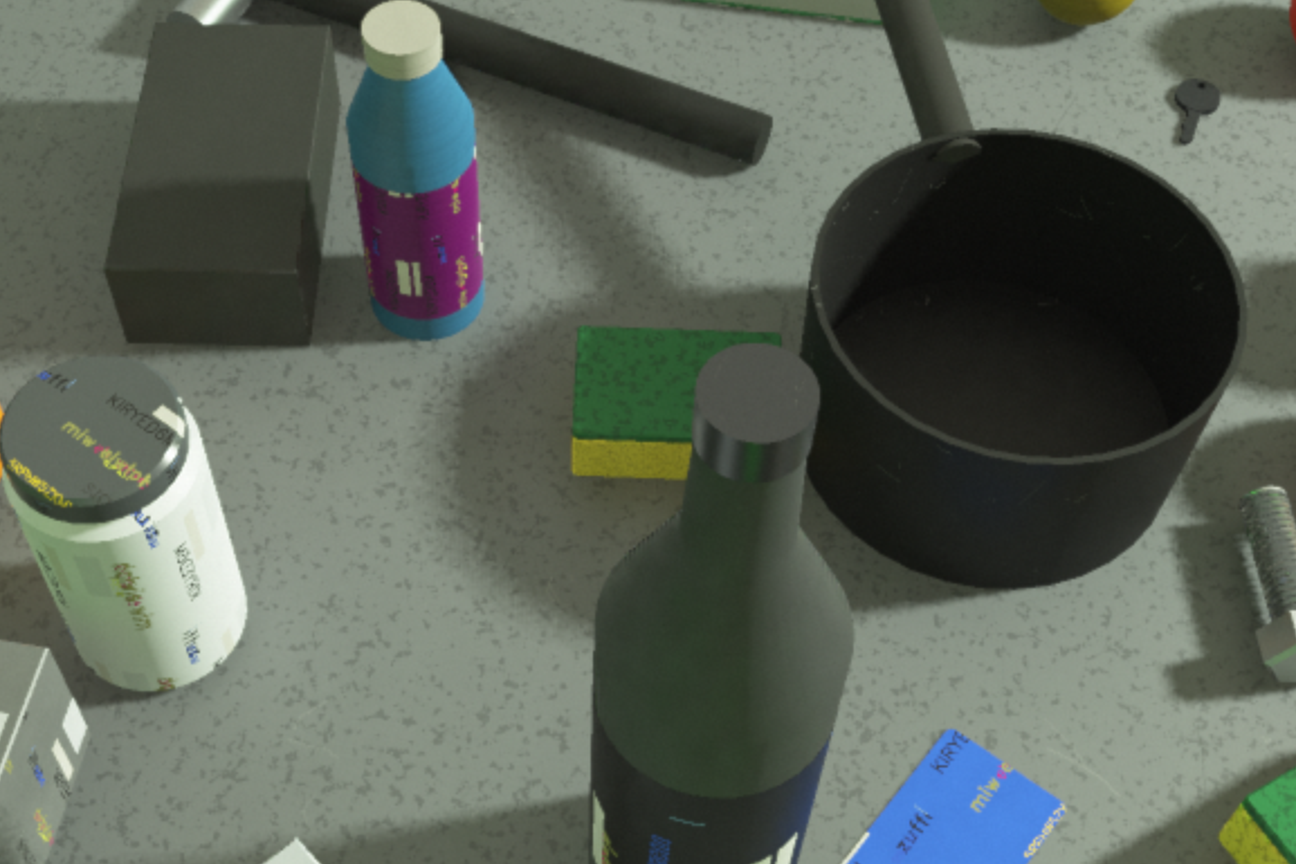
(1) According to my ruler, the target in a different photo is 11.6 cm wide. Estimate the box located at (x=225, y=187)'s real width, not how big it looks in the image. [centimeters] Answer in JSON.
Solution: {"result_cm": 8.8}
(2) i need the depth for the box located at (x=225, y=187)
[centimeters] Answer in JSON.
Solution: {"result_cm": 81.9}
